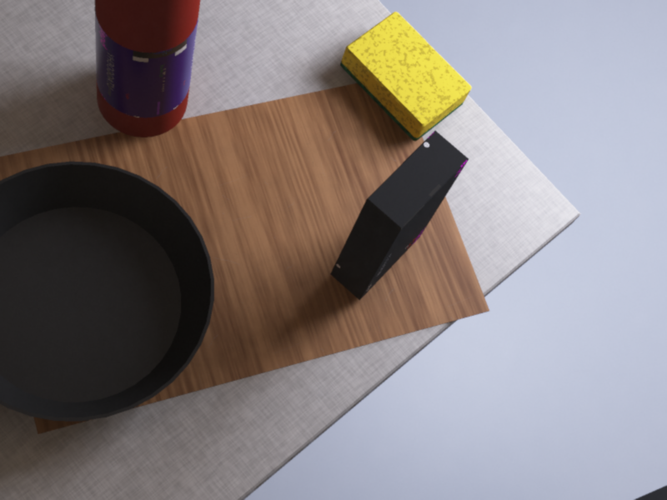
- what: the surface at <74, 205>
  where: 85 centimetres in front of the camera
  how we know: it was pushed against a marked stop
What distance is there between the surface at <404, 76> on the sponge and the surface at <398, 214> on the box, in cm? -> 20.5
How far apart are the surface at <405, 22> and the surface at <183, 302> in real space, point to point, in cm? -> 29.3
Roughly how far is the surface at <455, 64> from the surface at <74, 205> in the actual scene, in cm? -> 83.5
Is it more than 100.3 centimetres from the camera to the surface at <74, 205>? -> No.
